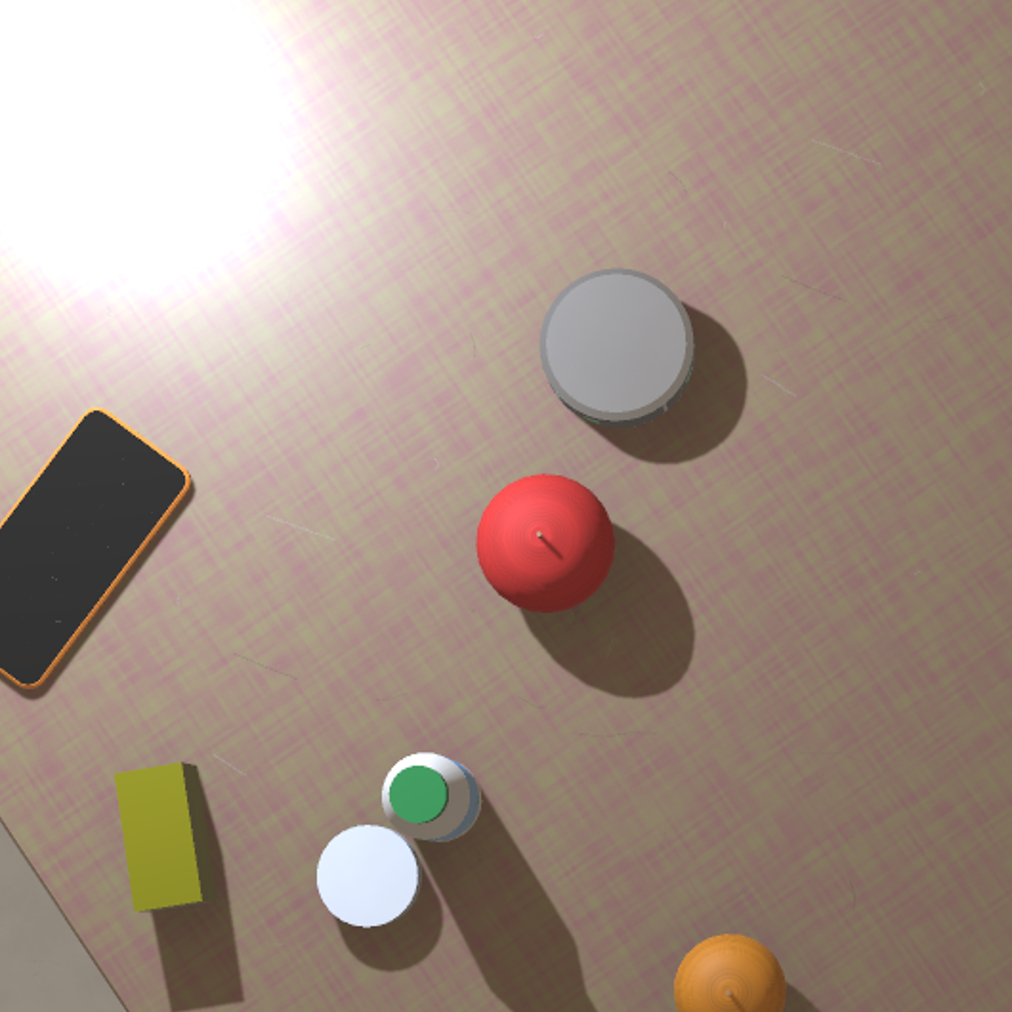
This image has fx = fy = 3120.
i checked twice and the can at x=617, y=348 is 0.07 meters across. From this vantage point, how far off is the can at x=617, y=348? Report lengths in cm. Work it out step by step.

Actual size ~ 7.0 cm (from the question)
Opposite edges: (541, 348), (694, 348)
Apparent size = 694 - 541 = 153 px
Depth = focal length * actual size / apparent size = 3120 * 7.0 / 153 = 142.7 cm
